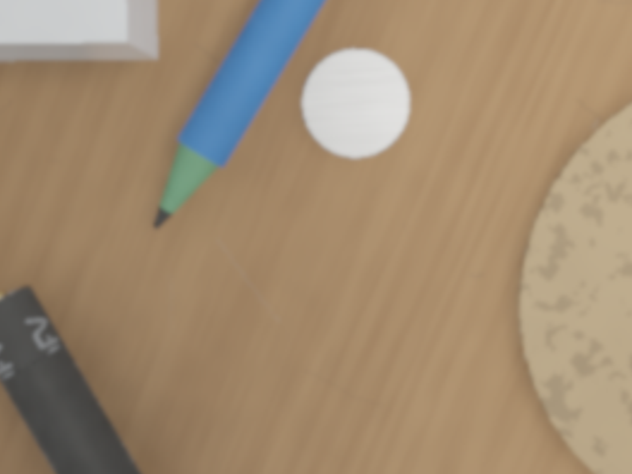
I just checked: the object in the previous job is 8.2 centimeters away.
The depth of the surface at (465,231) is 21 centimeters.
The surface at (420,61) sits 20.9 centimeters from the camera.
